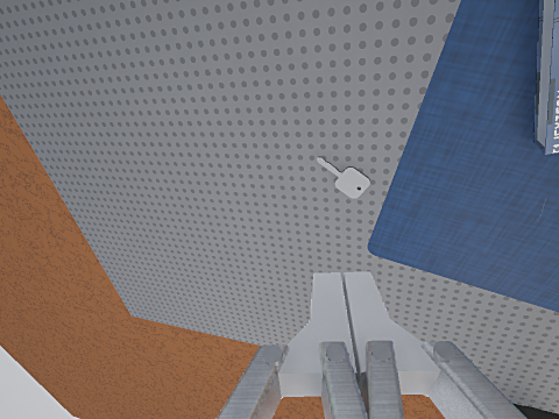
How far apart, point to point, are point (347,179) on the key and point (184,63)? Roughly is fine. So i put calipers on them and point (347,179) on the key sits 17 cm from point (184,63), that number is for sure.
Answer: 17 cm.
